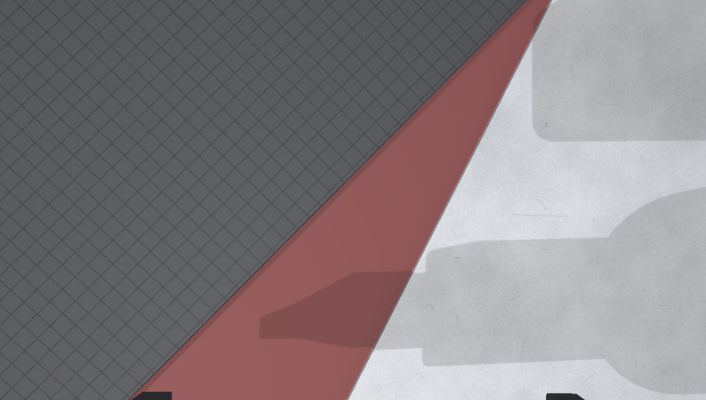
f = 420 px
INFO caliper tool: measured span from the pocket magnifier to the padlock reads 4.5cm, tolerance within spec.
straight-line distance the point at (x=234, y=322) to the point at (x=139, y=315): 76.6cm
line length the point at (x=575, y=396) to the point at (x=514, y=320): 5.8cm
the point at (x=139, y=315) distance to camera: 81.4cm
